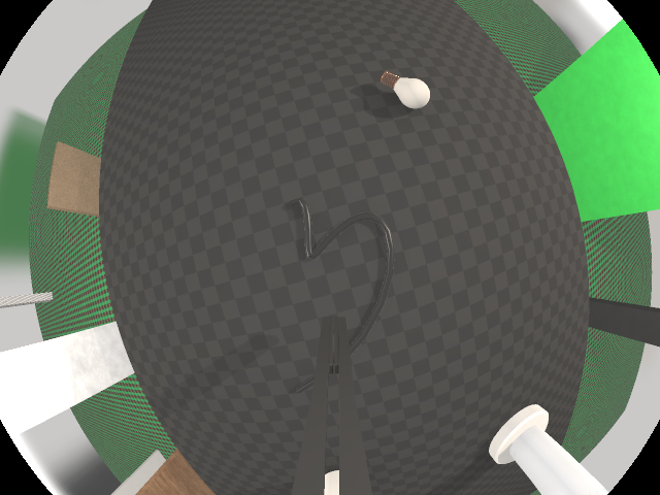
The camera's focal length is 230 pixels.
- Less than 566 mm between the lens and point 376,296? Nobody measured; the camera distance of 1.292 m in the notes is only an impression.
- yes
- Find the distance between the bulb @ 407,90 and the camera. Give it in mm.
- 152 mm
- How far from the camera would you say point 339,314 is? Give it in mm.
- 174 mm
